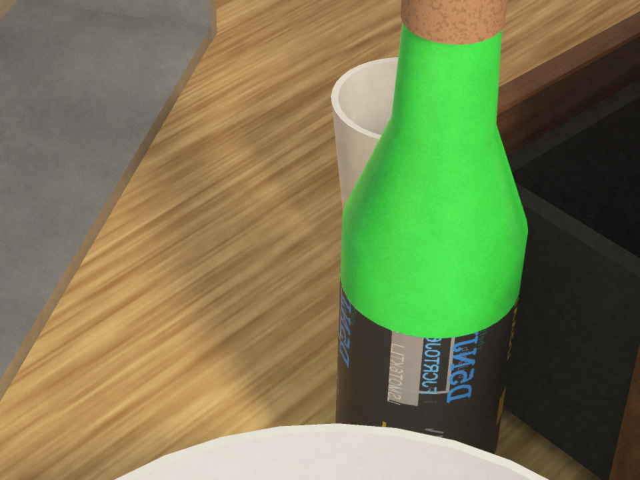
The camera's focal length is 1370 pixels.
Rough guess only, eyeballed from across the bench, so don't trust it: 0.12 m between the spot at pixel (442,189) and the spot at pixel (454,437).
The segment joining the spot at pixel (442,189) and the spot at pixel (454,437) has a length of 0.101 m.
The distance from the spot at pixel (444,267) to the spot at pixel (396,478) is 0.066 m.
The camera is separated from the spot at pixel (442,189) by 0.41 m.
